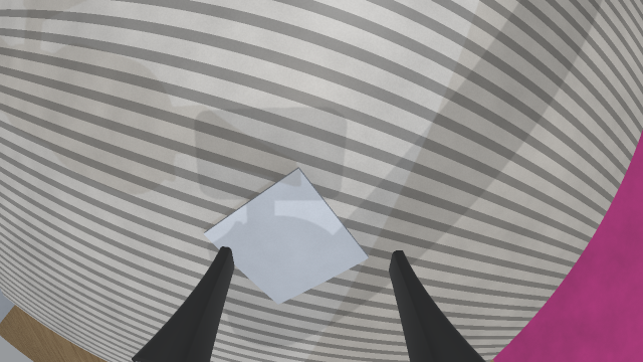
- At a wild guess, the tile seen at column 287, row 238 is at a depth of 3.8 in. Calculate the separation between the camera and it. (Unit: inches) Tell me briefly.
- The tile seen at column 287, row 238 sits about 6.3 in away.
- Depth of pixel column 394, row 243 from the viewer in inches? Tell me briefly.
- I'd say 6.5 in.
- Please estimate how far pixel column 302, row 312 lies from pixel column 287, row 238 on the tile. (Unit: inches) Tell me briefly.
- That's roughly 2.6 in.
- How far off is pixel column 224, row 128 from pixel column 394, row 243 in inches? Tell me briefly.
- About 4.5 in.
